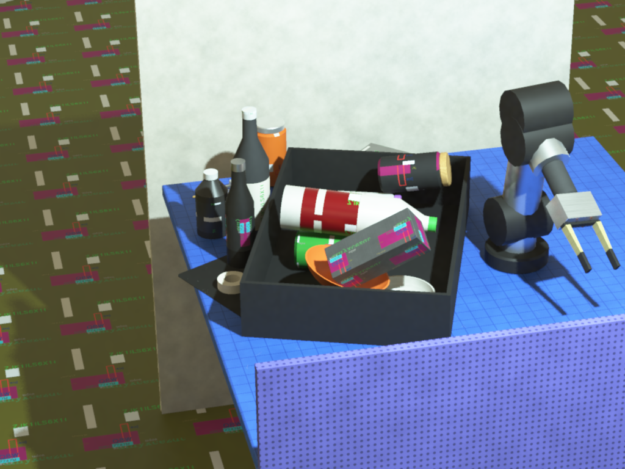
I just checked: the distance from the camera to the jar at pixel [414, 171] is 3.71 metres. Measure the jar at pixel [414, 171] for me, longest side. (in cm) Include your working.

Depth ≈ 371.0 cm (as stated)
Edges: (378, 175), (450, 168)
Span in pixels = √((450 - 378)² + (175 - 168)²) = 72 px
Focal length ≈ 1750 px
True span = depth · span in pixels / focal length = 371.0 · 72 / 1750 = 15.3 cm
